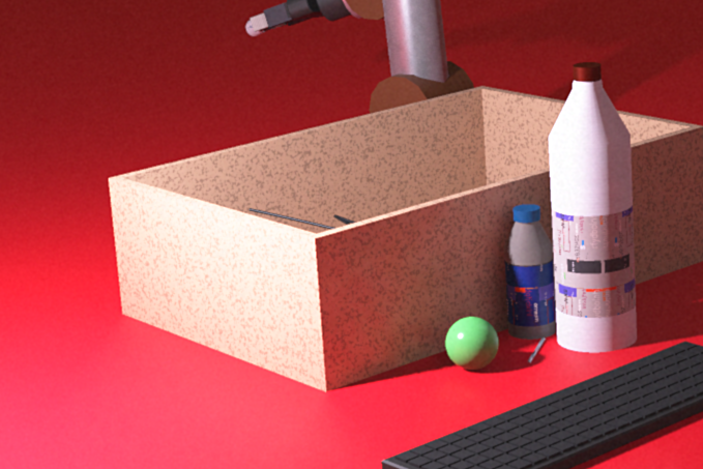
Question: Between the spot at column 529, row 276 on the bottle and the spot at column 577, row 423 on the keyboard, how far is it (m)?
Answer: Roughly 0.3 m

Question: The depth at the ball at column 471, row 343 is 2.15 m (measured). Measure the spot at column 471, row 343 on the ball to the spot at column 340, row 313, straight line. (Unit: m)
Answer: Roughly 0.14 m

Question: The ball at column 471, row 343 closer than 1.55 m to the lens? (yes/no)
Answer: No

